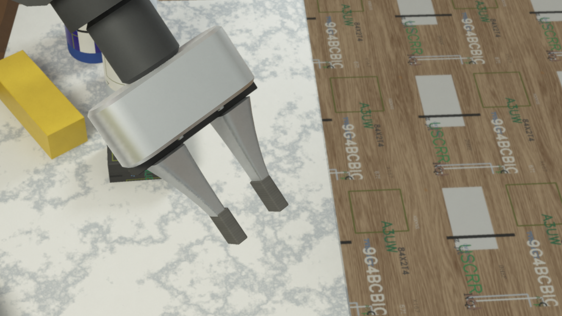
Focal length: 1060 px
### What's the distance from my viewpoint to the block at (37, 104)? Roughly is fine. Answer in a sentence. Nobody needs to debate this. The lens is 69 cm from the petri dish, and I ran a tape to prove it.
In camera coordinates, the block at (37, 104) has a depth of 102 cm.

